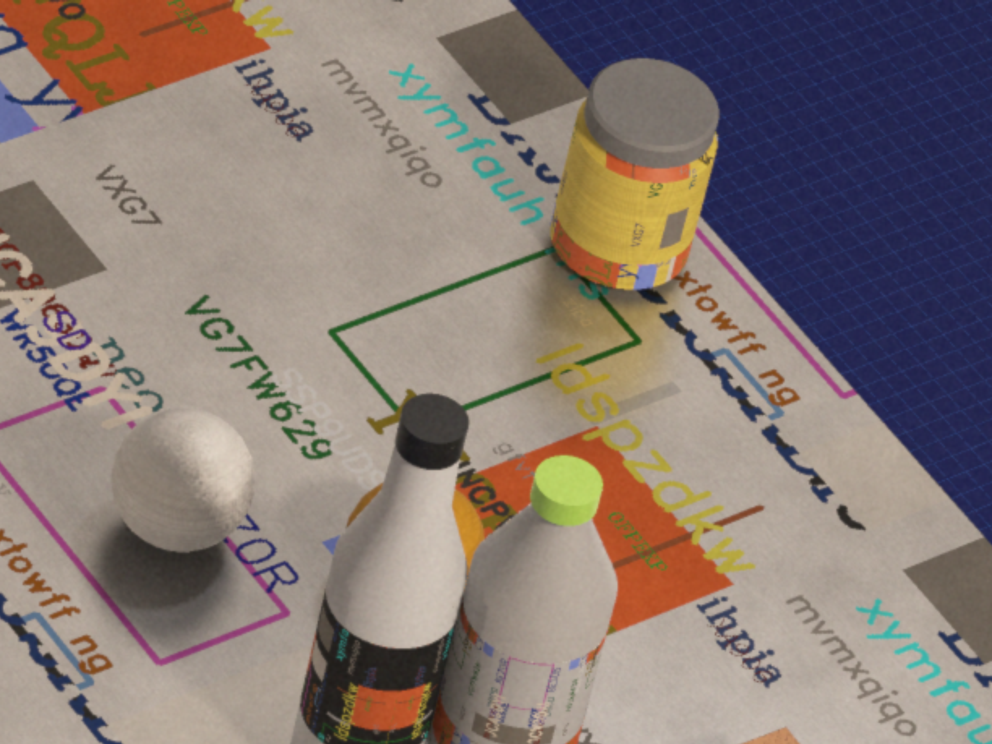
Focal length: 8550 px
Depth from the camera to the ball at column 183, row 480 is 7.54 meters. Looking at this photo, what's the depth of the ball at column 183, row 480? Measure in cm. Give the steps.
Depth ≈ 754.0 cm (given)
No estimate is needed, so the answer is 754.0 cm.
